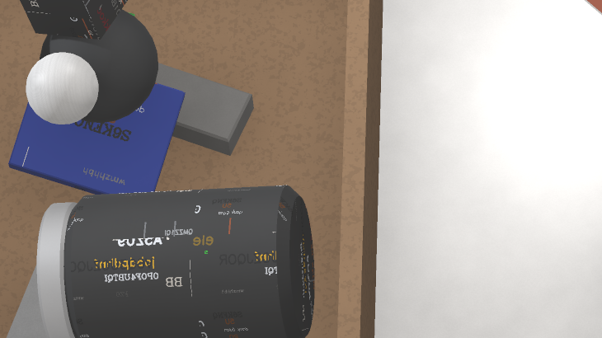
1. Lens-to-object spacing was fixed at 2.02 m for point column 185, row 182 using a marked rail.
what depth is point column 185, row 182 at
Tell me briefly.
Depth: 2.02 m.
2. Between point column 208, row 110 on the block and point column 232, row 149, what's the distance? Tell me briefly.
Straight line: 0.03 m.
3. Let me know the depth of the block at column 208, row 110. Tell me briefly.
It's 2.02 m away.
